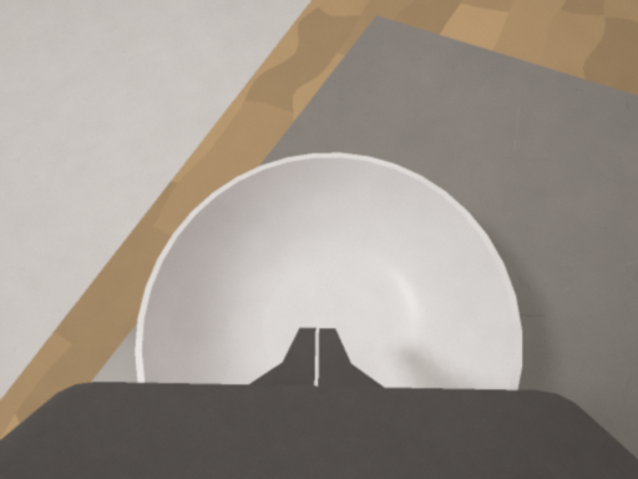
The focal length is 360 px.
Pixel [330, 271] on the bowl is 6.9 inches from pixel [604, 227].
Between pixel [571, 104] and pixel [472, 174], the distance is 3.9 inches.
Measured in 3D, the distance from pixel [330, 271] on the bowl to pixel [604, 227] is 6.9 inches.
